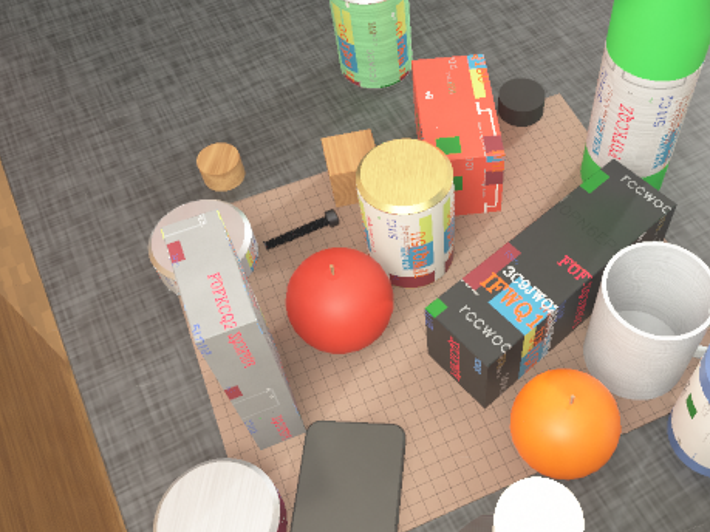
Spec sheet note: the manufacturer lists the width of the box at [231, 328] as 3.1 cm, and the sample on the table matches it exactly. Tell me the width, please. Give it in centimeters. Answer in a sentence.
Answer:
The true width of the box at [231, 328] is 3.1 cm.
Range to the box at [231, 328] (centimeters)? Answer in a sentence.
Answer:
The box at [231, 328] sits 34.2 cm from the camera.
